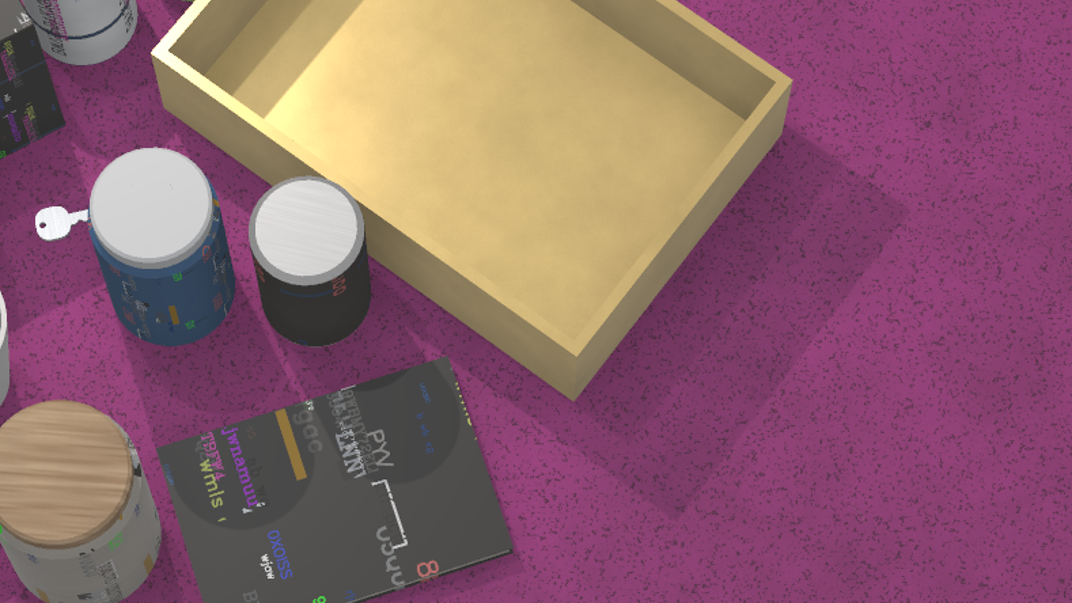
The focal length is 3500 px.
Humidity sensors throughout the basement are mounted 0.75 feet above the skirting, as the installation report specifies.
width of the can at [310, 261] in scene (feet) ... 0.2
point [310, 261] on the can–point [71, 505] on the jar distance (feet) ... 0.6
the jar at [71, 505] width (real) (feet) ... 0.3
